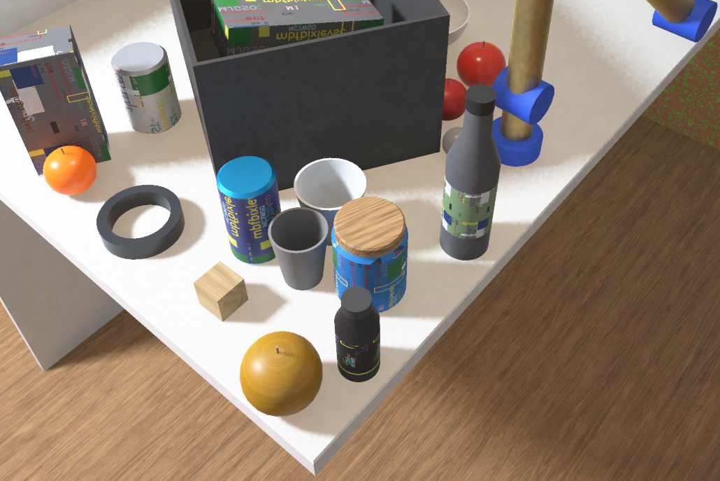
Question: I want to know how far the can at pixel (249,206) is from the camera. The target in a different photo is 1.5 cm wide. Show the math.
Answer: True span ≈ 6.3 cm
Edge pixels: (223, 214), (279, 206)
Span in pixels = √((279 - 223)² + (214 - 206)²) = 57 px
Focal length ≈ 760 px
Distance = focal length × true span / span in pixels = 760 × 6.3 / 57 = 84.0 cm
